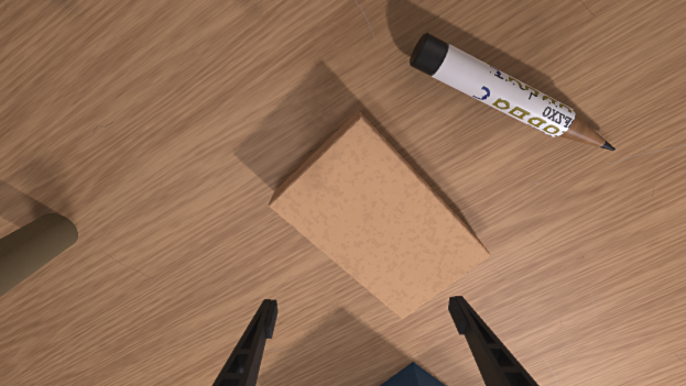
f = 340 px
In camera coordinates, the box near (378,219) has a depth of 0.2 metres.
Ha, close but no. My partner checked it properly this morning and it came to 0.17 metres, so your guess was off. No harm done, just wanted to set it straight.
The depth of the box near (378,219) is 0.17 metres.
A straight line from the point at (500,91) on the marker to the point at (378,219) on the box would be 0.08 metres long.
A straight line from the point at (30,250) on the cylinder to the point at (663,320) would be 0.38 metres long.
